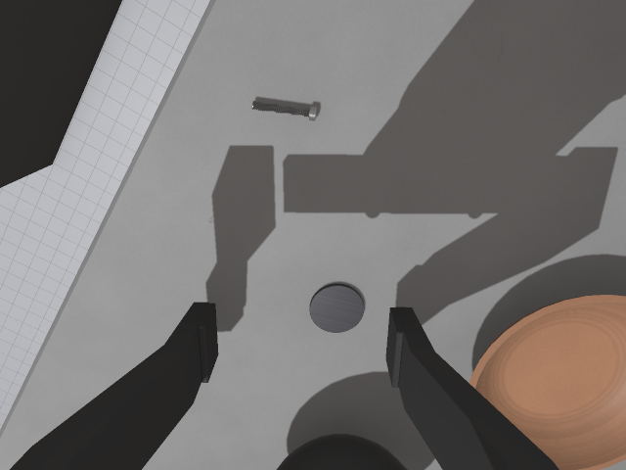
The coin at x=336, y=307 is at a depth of 182 millimeters.
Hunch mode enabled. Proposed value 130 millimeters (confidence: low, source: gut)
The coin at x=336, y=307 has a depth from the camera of 182 millimeters.
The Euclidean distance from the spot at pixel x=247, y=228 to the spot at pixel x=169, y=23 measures 907 millimeters.
